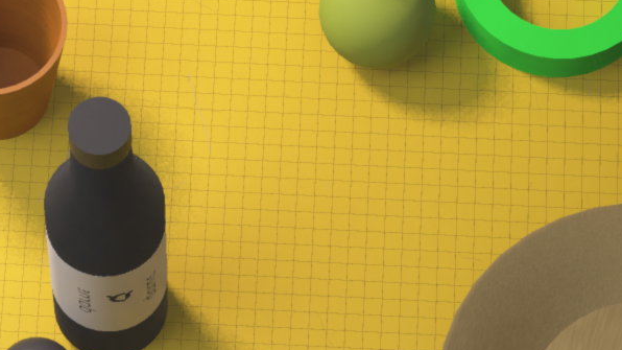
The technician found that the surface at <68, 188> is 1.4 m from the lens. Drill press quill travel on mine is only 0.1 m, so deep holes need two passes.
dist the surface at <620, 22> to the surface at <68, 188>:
0.28 m
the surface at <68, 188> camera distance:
1.4 m
